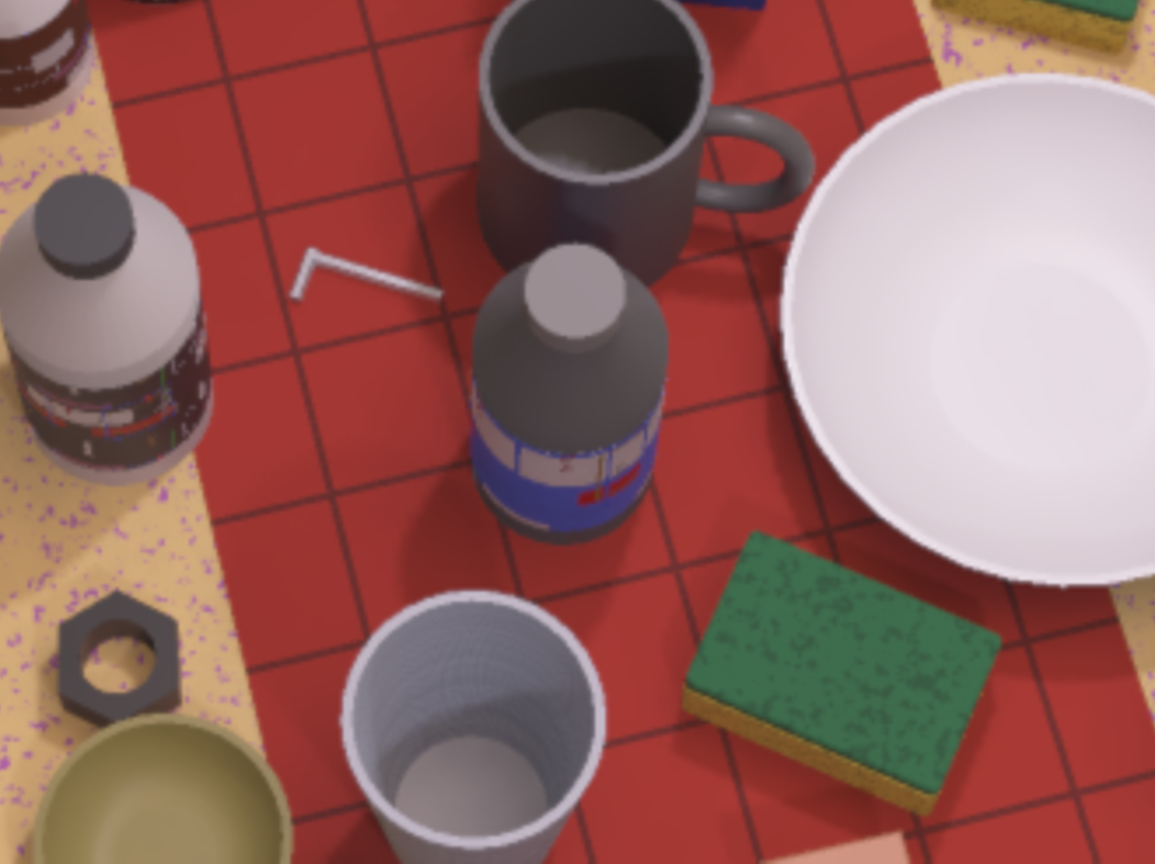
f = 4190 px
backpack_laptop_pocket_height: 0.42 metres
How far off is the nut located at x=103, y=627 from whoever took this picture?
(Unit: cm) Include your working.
True span ~ 3.9 cm
Opposite edges: (57, 659), (180, 659)
Apparent span = 180 - 57 = 123 px
Depth = focal length * true span / apparent span = 4190 * 3.9 / 123 = 132.9 cm
